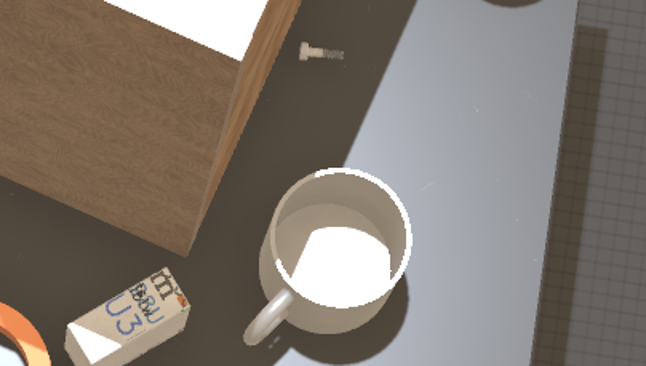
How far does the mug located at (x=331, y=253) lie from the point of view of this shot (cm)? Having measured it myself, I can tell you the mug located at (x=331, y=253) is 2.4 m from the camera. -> 240cm
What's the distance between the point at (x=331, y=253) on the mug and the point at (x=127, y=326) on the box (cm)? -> 17cm
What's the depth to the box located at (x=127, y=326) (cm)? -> 229cm
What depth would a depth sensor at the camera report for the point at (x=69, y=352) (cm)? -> 236cm
